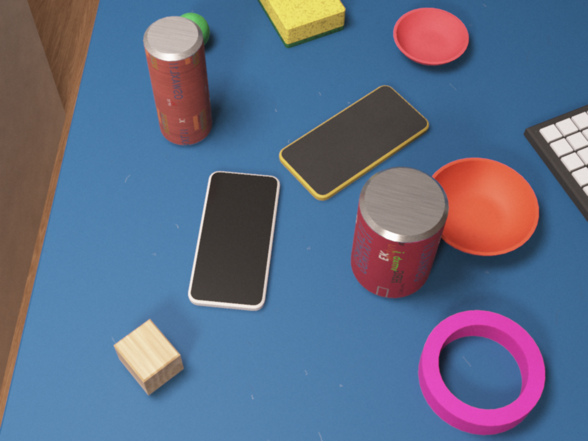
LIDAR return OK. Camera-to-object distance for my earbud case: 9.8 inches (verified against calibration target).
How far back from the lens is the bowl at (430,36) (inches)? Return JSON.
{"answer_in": 37.6}
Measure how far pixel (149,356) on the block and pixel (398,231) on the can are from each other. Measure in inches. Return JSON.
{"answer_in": 9.1}
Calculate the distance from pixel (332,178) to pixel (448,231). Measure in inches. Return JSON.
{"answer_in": 4.8}
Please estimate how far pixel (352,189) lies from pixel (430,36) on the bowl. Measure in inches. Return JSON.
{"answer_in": 8.6}
